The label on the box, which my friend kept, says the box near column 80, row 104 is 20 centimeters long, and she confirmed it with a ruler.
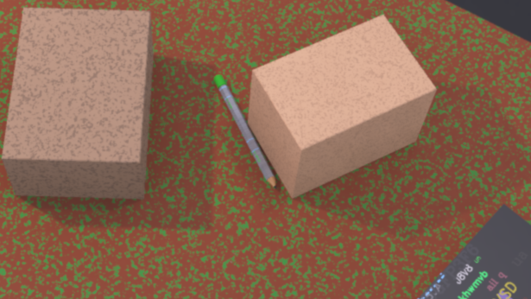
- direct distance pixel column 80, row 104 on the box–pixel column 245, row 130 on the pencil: 18.8 centimeters
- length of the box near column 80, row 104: 20 centimeters
